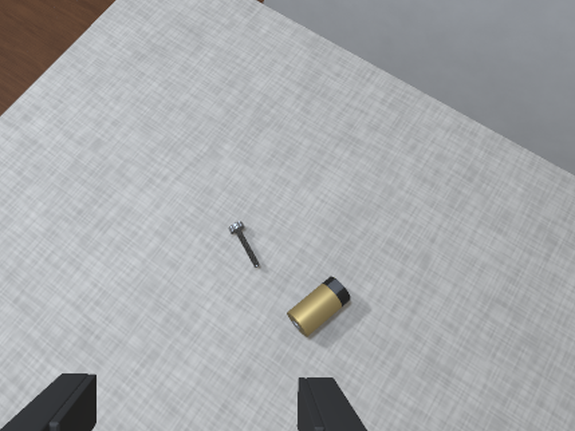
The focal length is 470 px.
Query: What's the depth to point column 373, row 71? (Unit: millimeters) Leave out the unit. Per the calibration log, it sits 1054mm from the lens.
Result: 1054
